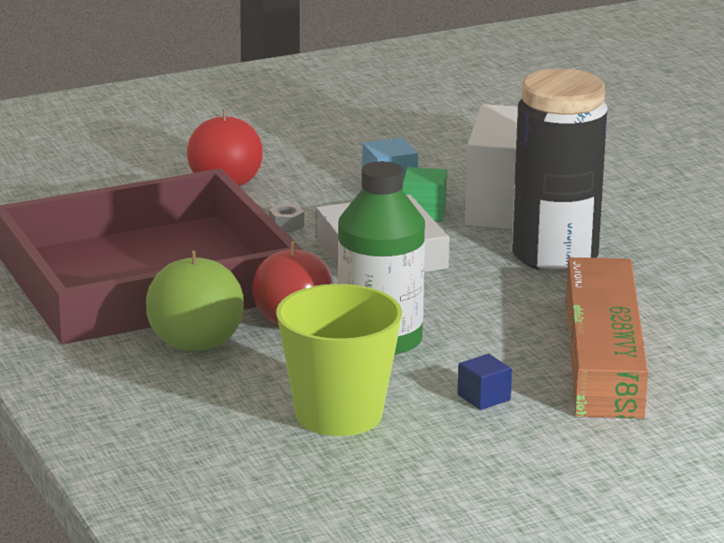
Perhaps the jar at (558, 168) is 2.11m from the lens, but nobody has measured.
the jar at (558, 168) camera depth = 1.74m.
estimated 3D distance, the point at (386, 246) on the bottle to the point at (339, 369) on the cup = 0.13m.
